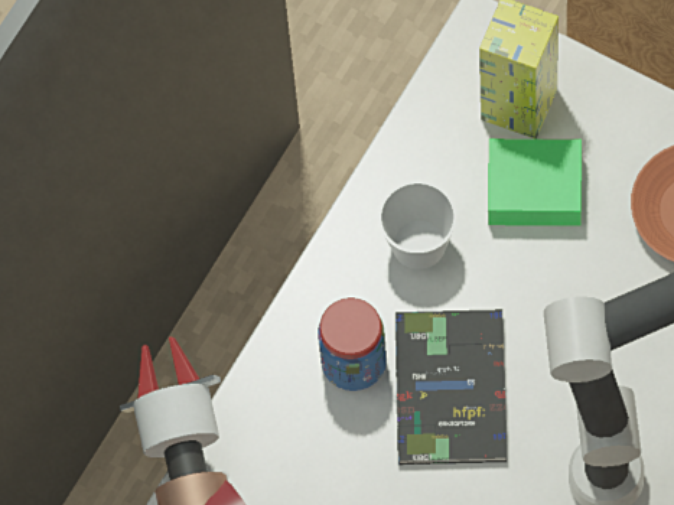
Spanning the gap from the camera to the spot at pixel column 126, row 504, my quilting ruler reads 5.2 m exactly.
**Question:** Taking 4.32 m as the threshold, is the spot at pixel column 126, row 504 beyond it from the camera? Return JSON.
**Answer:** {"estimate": true}

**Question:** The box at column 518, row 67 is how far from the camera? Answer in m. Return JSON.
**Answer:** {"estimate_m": 4.52}

